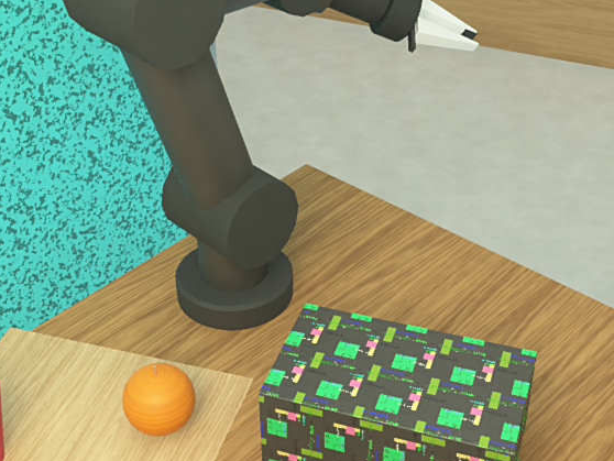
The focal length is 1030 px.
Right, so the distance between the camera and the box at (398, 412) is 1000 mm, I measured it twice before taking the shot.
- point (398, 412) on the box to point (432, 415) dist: 33 mm.
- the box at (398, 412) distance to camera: 1000 mm.
